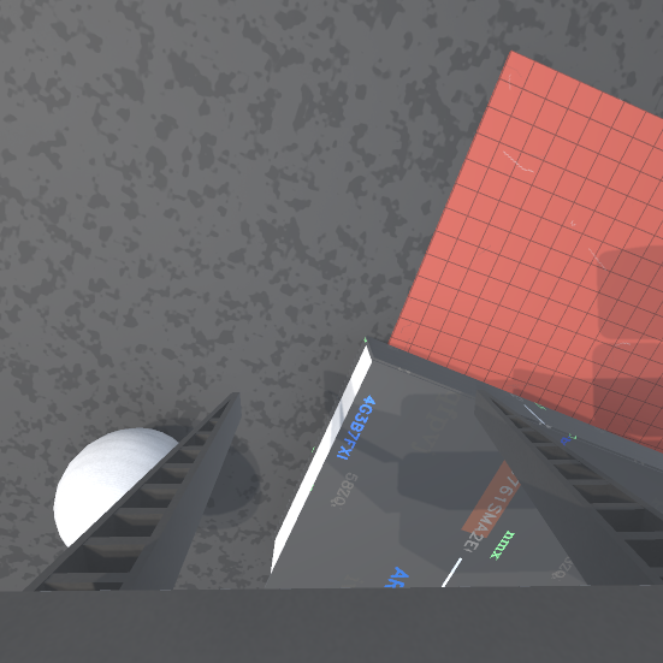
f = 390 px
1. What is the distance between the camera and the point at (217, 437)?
approximately 11.7 centimetres
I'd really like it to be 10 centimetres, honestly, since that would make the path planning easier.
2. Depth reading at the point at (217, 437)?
approximately 11.7 centimetres
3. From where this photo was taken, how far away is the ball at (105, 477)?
approximately 15.6 centimetres
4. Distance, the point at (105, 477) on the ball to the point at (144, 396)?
approximately 4.8 centimetres
